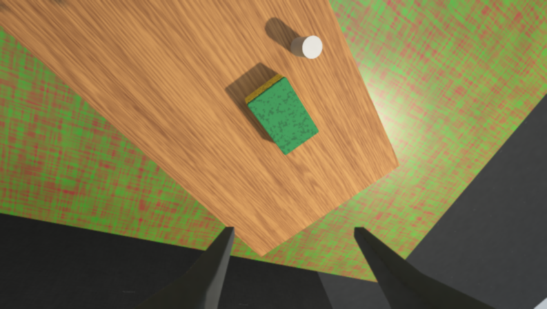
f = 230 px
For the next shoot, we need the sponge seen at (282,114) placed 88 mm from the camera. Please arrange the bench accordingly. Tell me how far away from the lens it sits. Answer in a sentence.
The depth at the sponge seen at (282,114) is 314 mm.

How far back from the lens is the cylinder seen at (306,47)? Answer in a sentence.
The depth of the cylinder seen at (306,47) is 272 mm.

